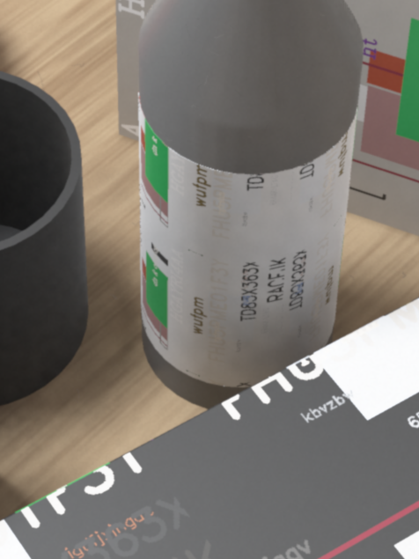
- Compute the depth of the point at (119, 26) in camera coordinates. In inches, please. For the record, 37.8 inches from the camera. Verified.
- 37.8 inches
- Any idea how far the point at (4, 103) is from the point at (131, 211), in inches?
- 4.3 inches
